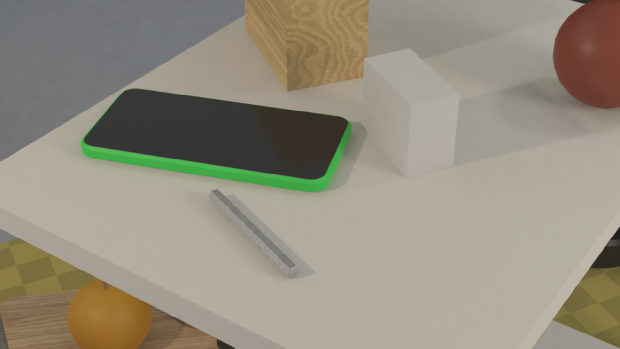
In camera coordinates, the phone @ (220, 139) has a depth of 23.3 in.
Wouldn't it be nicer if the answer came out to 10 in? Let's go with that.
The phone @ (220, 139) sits 23.3 in from the camera.
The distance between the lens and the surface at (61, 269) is 39.7 in.
